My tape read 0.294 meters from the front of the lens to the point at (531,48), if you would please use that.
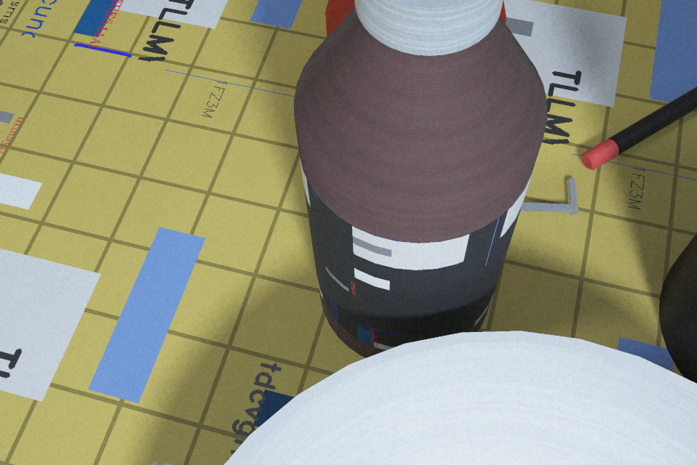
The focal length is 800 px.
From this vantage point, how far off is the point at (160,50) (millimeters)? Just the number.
298
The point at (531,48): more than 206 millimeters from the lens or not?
Yes
